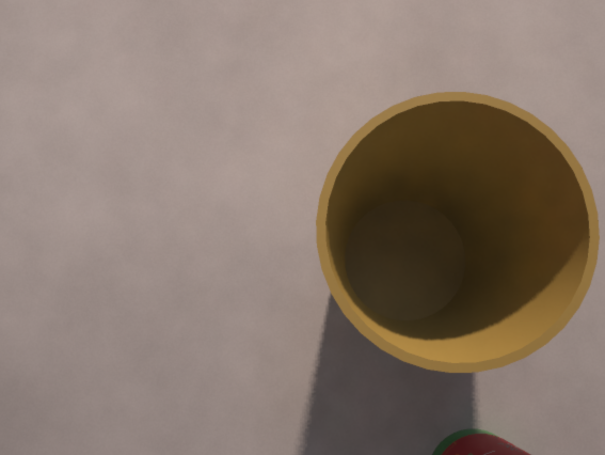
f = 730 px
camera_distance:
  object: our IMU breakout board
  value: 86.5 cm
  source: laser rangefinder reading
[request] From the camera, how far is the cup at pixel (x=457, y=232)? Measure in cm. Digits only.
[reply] 33.9
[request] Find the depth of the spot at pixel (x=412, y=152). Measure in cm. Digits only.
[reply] 27.6
